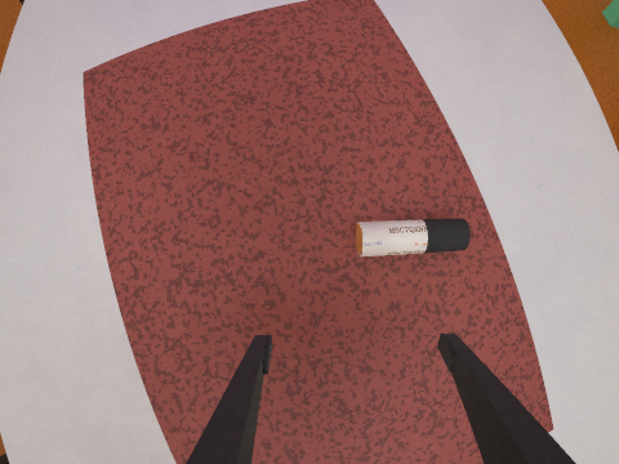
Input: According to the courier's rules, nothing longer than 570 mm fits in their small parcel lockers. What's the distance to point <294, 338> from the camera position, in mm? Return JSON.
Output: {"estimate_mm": 211}
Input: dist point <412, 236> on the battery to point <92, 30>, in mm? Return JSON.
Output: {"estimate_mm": 321}
